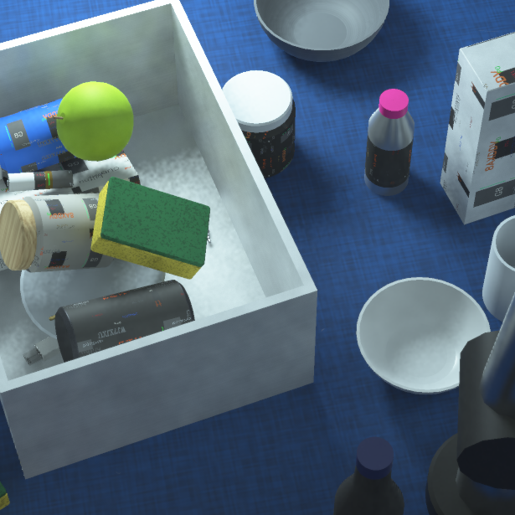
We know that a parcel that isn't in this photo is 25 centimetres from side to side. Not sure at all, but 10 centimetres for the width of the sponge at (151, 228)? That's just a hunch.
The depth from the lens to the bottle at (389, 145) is 162 centimetres.
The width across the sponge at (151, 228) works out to 8 centimetres.
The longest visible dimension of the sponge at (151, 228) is 11 centimetres.
